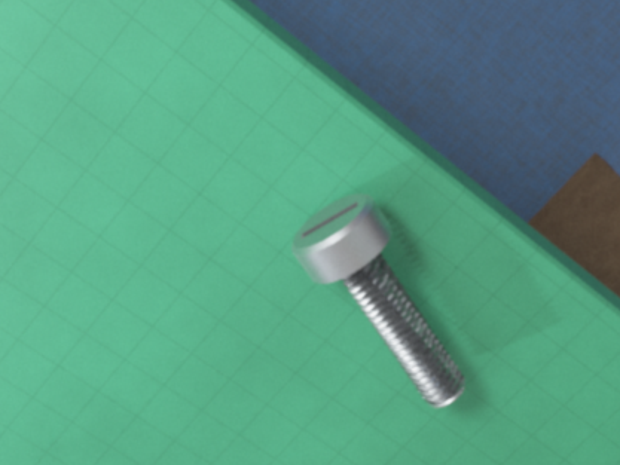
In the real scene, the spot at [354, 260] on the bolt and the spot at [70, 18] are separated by 0.143 meters, point to point.
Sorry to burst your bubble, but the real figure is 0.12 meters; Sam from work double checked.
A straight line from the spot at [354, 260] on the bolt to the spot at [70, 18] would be 0.12 meters long.
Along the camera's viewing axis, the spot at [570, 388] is 0.33 meters out.
